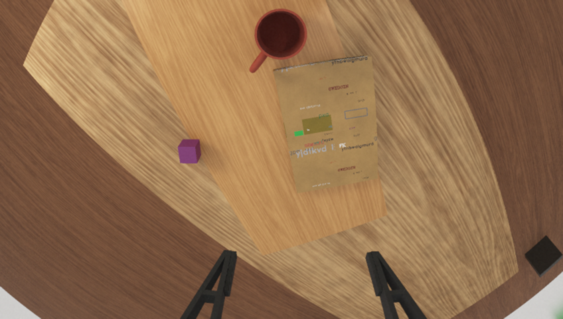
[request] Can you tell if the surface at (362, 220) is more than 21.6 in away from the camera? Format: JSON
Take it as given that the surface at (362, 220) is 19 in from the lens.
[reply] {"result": false}
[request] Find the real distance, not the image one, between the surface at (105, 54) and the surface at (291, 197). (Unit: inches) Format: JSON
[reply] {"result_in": 14.3}
